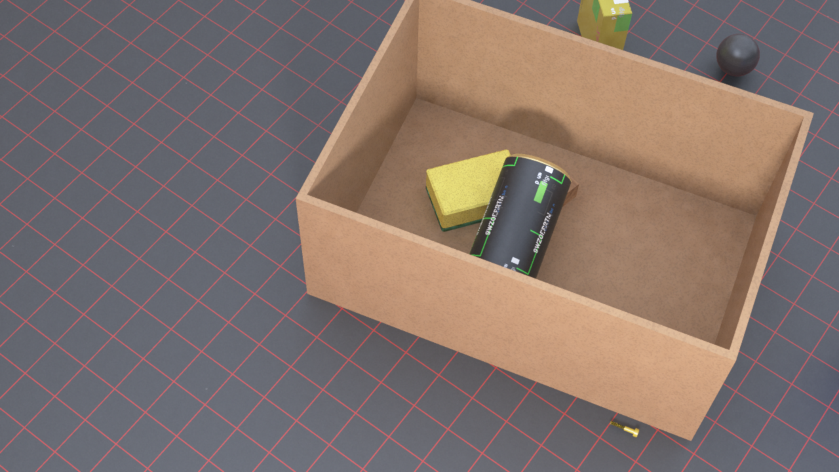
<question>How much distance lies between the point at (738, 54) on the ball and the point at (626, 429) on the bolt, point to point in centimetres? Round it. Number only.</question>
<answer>43</answer>
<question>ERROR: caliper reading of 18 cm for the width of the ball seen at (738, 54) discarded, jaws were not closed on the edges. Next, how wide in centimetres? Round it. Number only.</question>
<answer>4</answer>
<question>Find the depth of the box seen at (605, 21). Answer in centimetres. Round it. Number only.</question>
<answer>127</answer>
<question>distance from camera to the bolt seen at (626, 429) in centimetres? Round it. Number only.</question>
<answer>113</answer>
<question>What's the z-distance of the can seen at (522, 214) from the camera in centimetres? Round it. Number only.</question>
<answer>115</answer>
